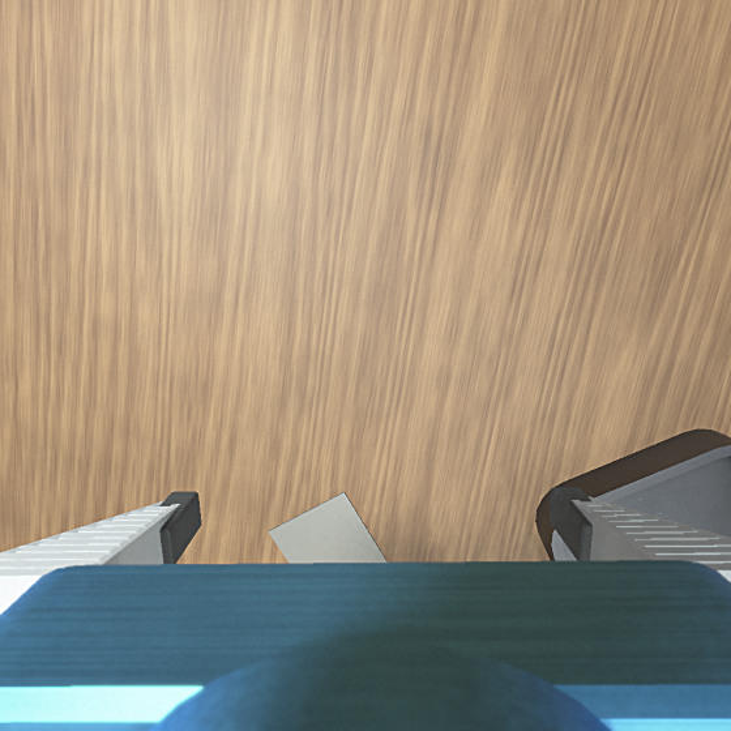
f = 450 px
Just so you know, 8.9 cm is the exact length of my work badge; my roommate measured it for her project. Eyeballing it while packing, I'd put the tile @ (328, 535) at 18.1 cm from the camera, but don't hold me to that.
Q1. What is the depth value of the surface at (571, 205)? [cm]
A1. about 29.3 cm

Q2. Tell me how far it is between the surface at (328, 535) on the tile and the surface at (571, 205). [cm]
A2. about 28.9 cm

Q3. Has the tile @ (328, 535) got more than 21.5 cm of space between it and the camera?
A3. yes

